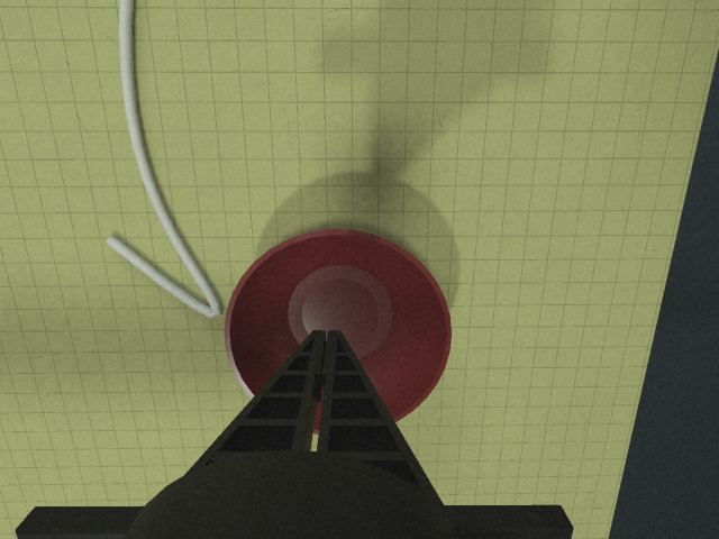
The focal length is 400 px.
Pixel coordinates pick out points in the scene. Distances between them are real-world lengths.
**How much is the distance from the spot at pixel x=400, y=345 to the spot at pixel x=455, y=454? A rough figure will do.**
11 centimetres

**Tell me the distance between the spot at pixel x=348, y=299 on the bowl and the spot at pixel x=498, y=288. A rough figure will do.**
10 centimetres

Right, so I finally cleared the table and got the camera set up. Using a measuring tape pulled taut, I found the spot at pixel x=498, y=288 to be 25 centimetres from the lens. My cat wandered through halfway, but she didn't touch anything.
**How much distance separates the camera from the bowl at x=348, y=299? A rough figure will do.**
25 centimetres

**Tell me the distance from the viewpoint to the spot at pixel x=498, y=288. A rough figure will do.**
25 centimetres

